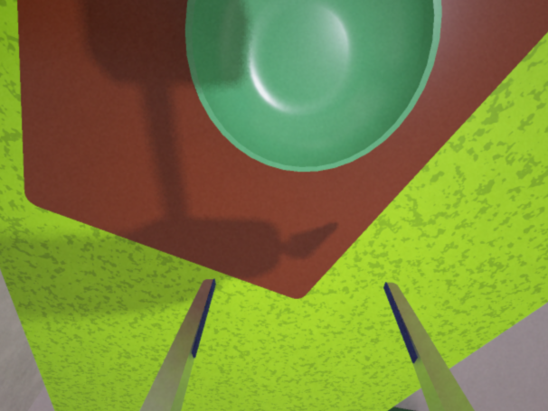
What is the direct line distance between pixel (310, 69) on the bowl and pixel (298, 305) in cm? Around 22.1 cm.
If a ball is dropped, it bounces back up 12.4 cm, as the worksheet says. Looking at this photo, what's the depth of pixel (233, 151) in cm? Around 18.1 cm.
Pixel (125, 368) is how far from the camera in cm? Around 36.6 cm.
